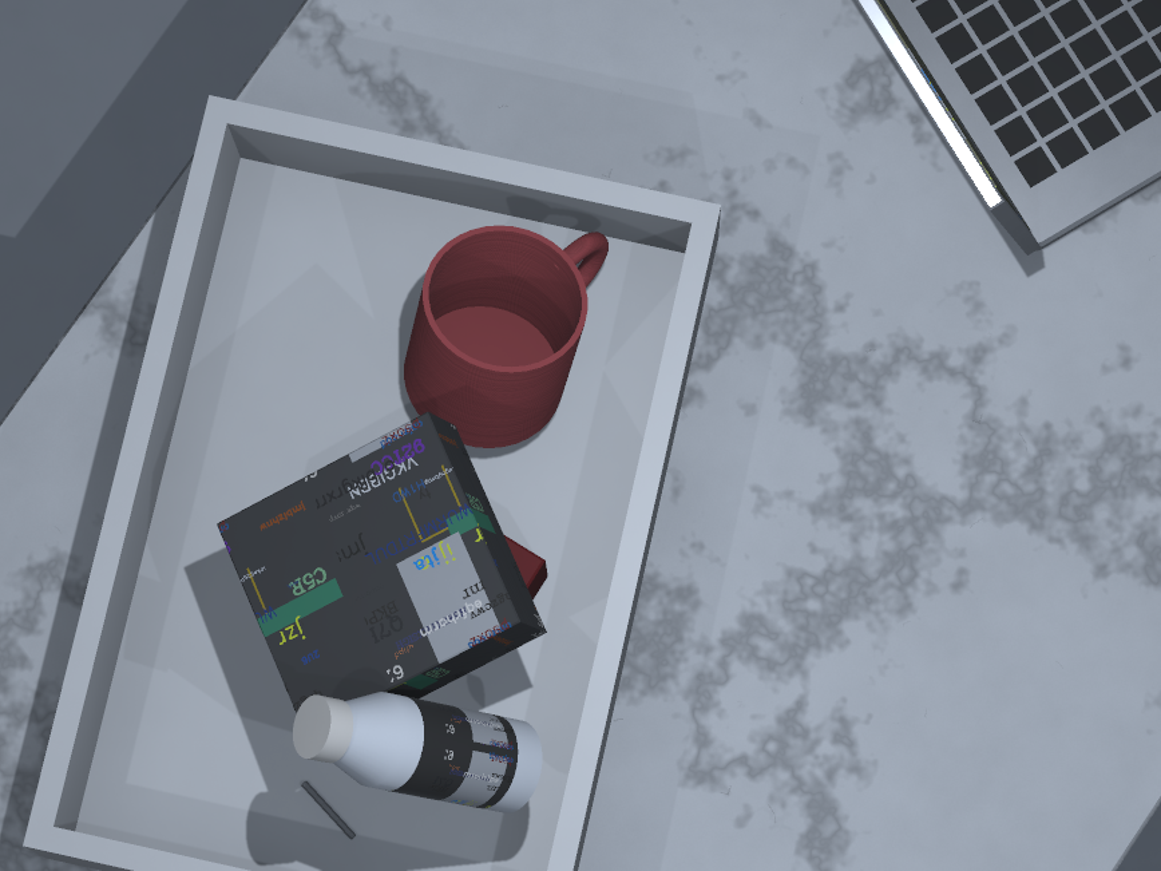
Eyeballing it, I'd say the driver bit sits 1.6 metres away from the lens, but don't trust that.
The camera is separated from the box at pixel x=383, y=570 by 2 metres.
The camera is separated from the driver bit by 2.1 metres.
